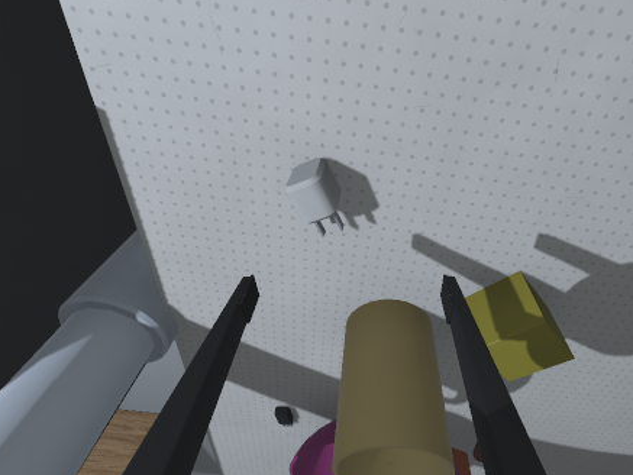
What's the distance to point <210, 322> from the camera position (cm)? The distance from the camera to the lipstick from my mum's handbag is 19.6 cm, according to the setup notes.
about 32 cm
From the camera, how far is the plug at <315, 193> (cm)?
about 18.7 cm
